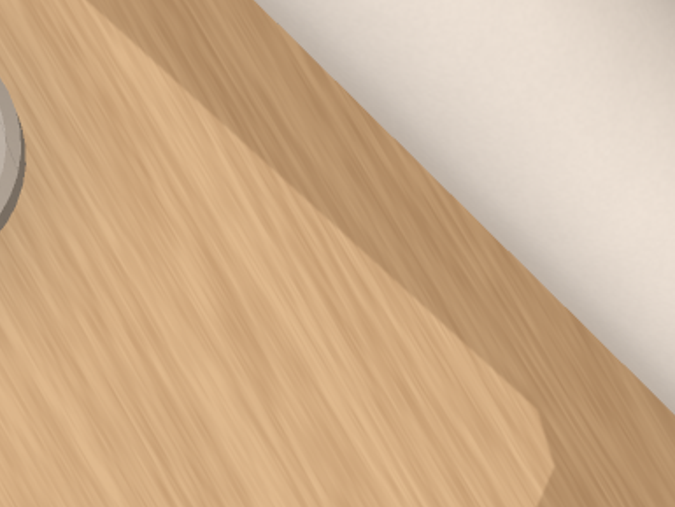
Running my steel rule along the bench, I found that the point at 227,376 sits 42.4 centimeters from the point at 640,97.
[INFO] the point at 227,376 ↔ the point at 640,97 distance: 42.4 centimeters
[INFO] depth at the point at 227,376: 71.1 centimeters
